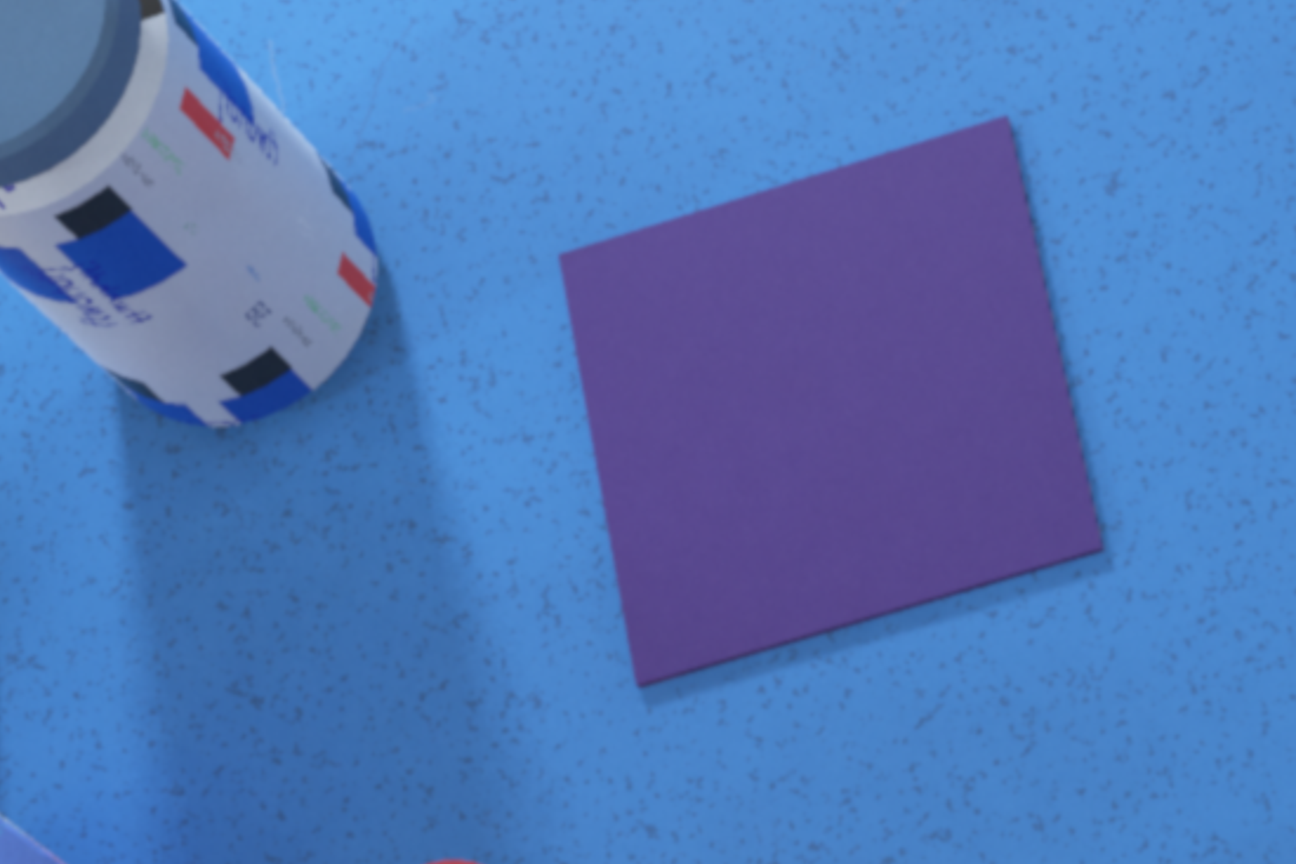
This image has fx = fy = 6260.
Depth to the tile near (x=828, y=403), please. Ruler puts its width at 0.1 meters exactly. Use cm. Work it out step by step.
Actual size ≈ 10.0 cm (as stated)
Edges: (597, 468), (1053, 333)
Size in pixels = √((1053 − 597)² + (468 − 333)²) = 476 px
Depth = focal length × actual size ÷ size in pixels = 6260 × 10.0 ÷ 476 = 131.5 cm
